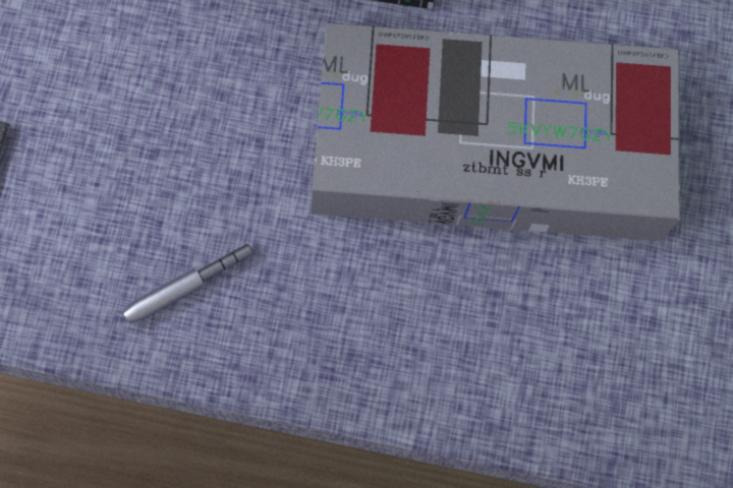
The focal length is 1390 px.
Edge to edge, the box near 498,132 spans 4 inches.
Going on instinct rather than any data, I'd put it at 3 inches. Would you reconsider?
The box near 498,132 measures 4 inches across.
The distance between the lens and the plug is 27 inches.
